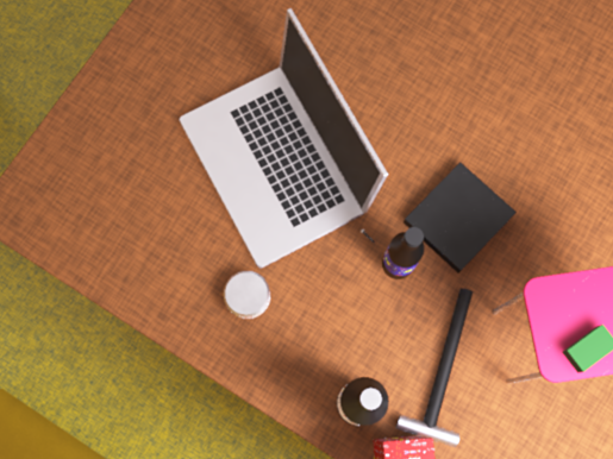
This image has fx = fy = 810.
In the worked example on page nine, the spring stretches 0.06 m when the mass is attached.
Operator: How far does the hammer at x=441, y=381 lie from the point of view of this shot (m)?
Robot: 1.44 m.
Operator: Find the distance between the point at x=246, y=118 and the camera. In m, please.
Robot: 1.57 m.
